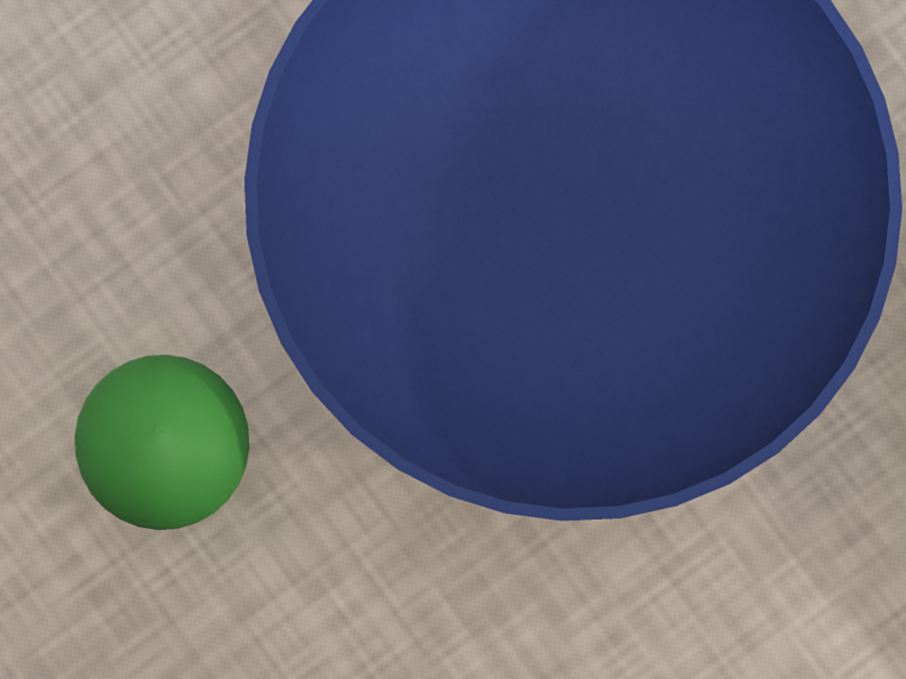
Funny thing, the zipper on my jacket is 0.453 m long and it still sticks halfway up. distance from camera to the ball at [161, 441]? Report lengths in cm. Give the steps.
Real span ≈ 4.2 cm
Opposite edges: (75, 442), (248, 442)
Span in pixels = 248 - 75 = 173 px
Focal length ≈ 4380 px
Distance = focal length · real span / span in pixels = 4380 · 4.2 / 173 = 106.3 cm
